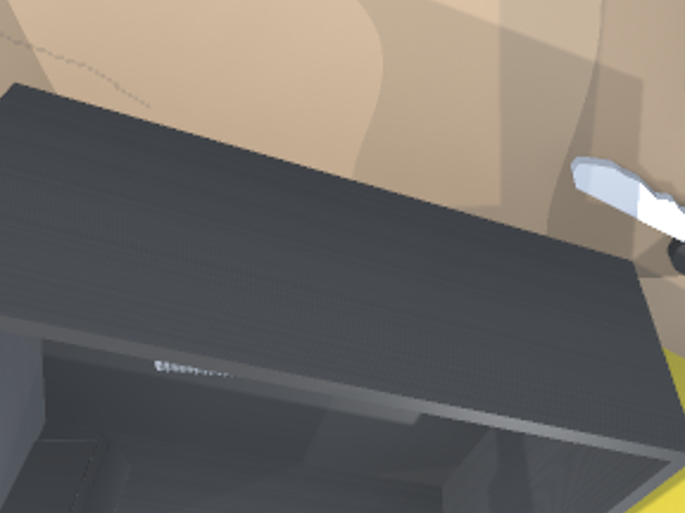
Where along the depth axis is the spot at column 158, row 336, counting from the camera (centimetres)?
9 centimetres

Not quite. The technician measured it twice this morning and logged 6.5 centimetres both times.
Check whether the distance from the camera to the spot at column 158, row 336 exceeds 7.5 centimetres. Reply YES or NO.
NO

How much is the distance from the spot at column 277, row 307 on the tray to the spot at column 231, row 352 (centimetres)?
0.8 centimetres

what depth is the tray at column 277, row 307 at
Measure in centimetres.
7.1 centimetres

